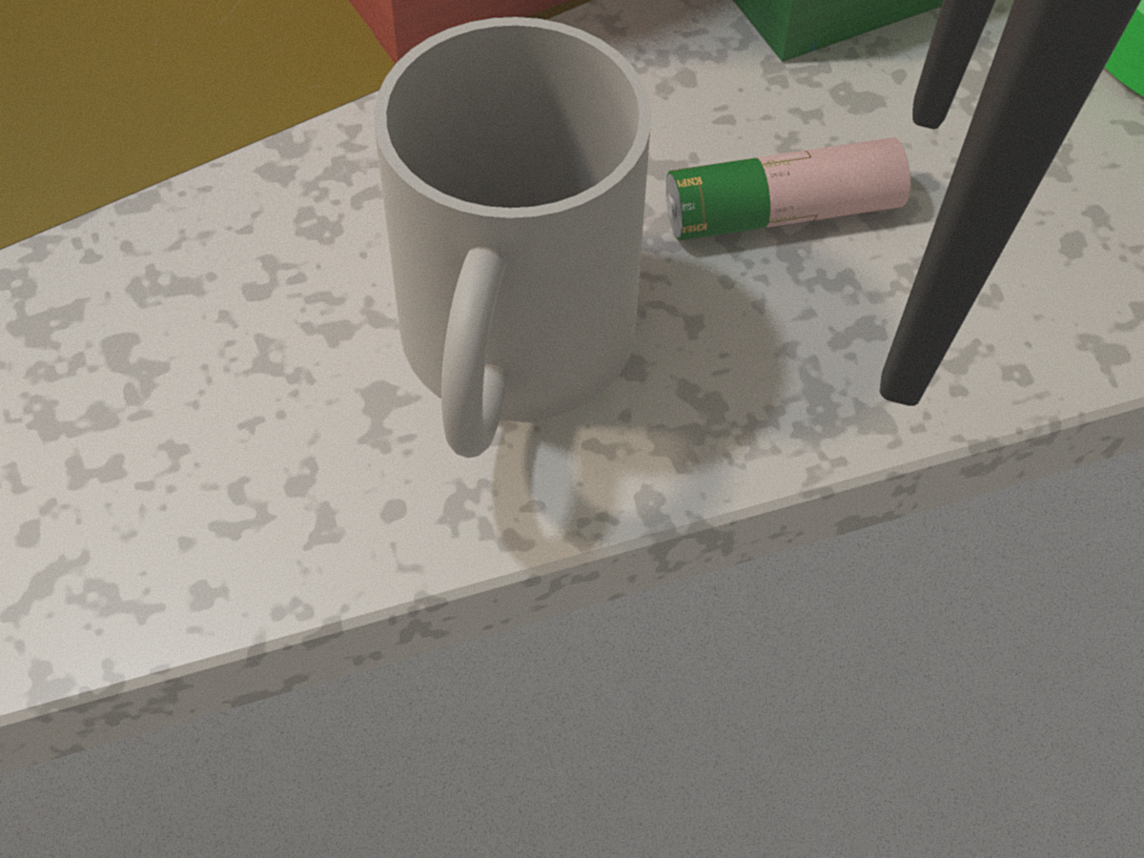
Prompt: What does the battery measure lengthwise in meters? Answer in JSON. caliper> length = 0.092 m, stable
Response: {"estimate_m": 0.092}

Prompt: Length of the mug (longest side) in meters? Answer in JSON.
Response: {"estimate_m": 0.137}

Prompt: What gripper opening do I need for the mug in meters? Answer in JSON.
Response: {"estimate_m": 0.083}

